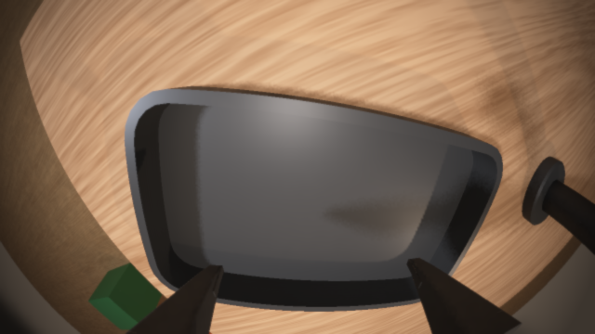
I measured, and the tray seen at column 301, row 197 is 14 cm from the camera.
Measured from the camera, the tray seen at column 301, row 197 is 14 cm away.
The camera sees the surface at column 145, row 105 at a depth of 9 cm.
